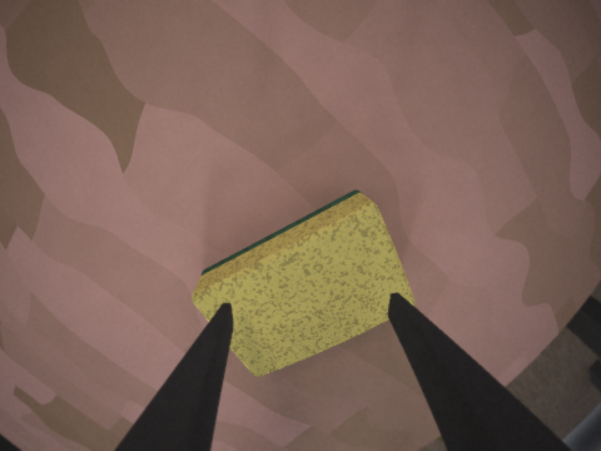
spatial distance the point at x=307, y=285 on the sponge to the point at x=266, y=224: 0.038 m
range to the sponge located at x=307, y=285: 0.131 m
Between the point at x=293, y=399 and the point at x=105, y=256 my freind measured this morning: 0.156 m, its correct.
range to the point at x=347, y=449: 0.224 m
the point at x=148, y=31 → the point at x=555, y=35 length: 0.246 m
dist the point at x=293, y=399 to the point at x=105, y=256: 0.156 m
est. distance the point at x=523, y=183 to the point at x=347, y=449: 0.254 m
